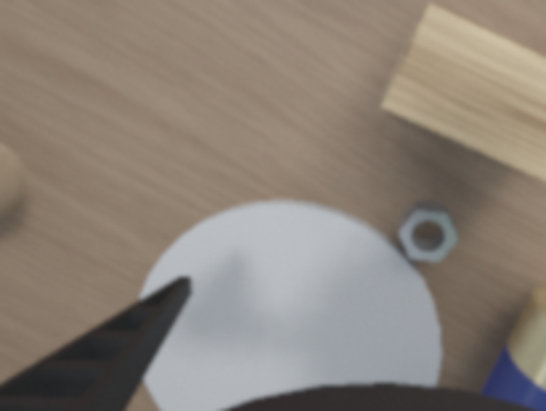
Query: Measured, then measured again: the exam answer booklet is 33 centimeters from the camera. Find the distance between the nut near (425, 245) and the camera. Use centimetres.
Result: 16 centimeters, roughly.
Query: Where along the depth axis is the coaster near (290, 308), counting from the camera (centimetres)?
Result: The depth is 18 centimeters.
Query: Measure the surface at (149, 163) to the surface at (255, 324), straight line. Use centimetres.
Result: They're about 6 centimeters apart.
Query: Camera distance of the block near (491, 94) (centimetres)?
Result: Depth: 12 centimeters.
